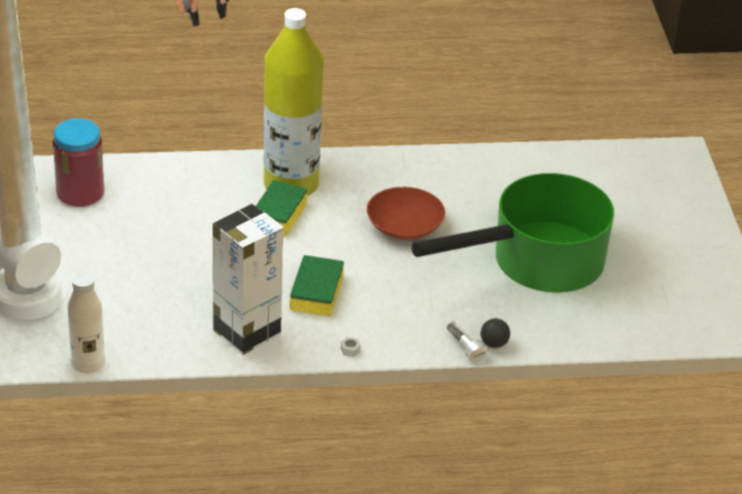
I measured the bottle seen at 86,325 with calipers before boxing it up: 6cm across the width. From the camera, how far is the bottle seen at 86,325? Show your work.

Real size ≈ 6.0 cm (your figure)
Edges: (68, 323), (102, 321)
Size in pixels = √((102 − 68)² + (323 − 321)²) = 34 px
Focal length ≈ 2000 px
Distance from the camera = focal length × real size / size in pixels = 2000 × 6.0 / 34 = 352.9 cm
